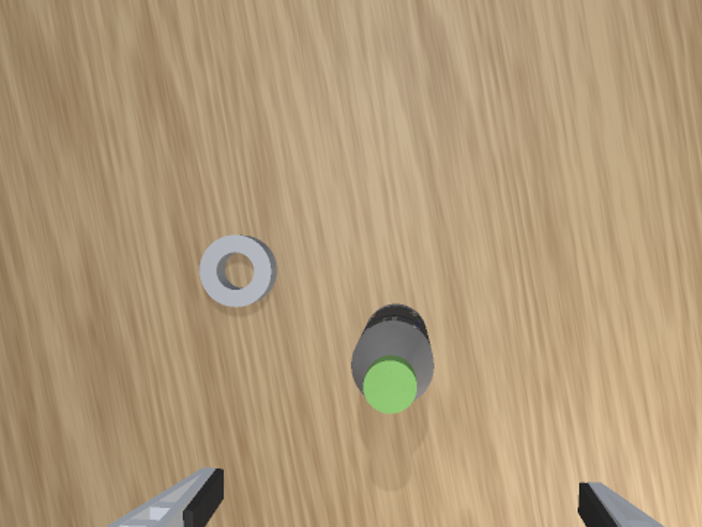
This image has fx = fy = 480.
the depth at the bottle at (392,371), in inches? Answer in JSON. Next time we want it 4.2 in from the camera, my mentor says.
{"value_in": 10.5}
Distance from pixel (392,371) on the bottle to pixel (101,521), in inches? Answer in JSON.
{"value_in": 14.2}
